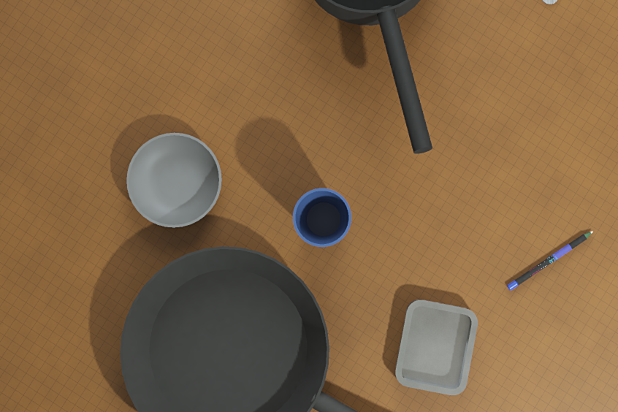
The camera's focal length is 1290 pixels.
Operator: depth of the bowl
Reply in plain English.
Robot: Approximately 1.53 meters.
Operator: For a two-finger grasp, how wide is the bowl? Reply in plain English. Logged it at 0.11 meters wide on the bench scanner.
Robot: 0.11 meters
